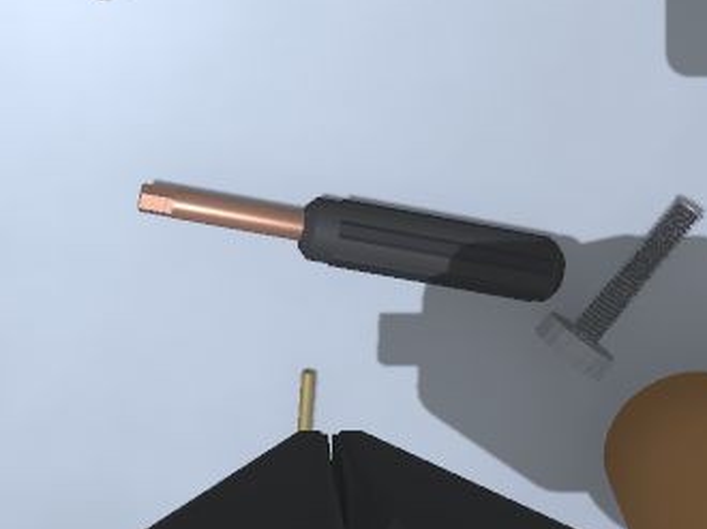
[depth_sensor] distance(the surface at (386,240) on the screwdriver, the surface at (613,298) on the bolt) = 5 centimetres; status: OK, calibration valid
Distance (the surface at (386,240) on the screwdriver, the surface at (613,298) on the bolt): 5 centimetres.
